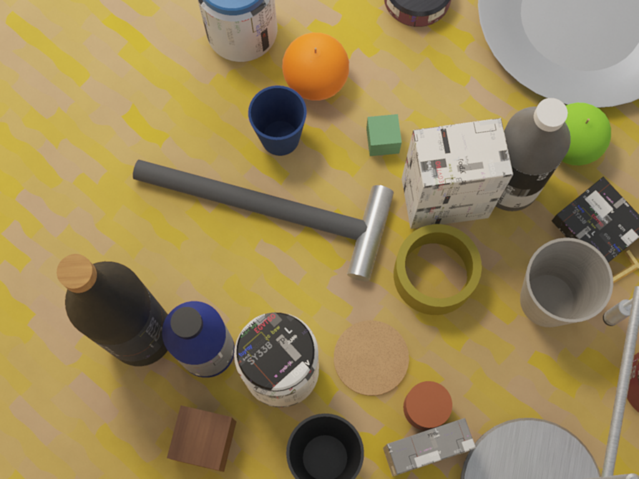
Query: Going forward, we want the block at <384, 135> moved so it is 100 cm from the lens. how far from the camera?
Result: Close to 112.2 cm.
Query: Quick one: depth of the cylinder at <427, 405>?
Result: That's 103.4 cm.
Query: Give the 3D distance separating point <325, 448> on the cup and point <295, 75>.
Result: Roughly 42.7 cm.
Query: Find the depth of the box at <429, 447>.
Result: 99 cm or so.
